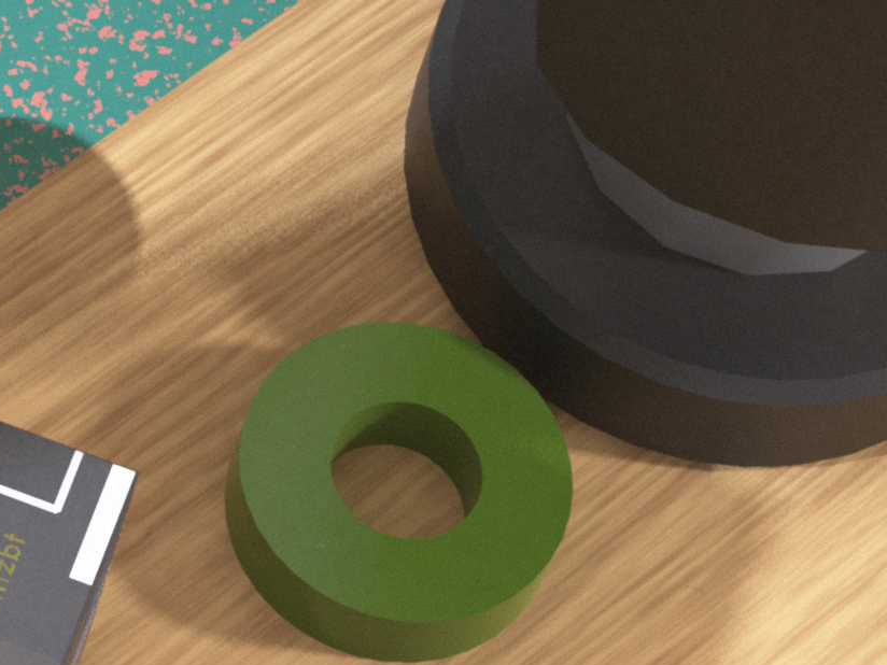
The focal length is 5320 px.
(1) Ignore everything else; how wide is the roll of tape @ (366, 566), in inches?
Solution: approx. 2.7 inches
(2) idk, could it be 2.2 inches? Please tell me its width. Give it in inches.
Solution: approx. 2.7 inches
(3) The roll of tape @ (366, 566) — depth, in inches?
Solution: approx. 42.7 inches
